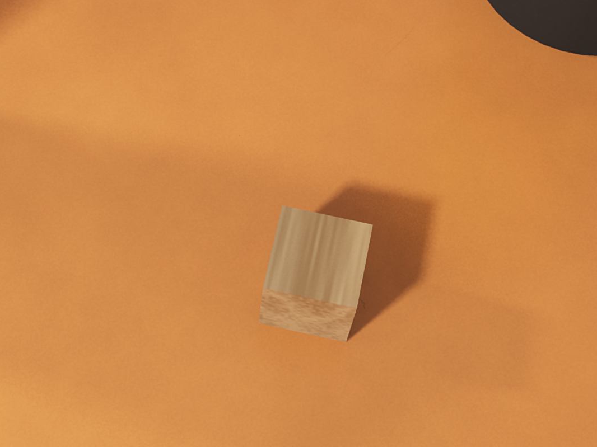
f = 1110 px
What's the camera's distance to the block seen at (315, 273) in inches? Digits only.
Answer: 11.9
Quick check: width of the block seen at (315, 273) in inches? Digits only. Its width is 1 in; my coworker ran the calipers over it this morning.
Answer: 1
